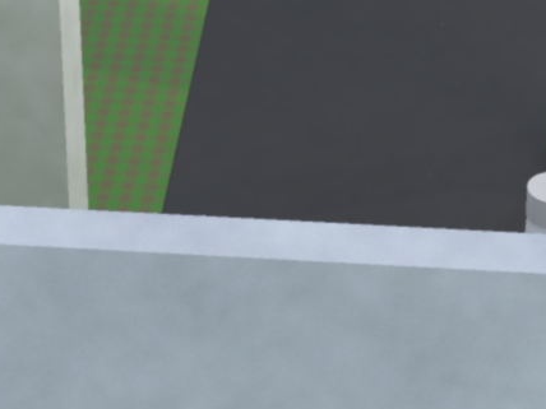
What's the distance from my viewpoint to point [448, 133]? Approx. 199 cm
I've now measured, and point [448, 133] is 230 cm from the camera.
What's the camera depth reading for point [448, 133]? 230 cm
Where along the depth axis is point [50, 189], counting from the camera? Approx. 316 cm
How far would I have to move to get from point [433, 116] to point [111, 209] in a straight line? Approx. 128 cm
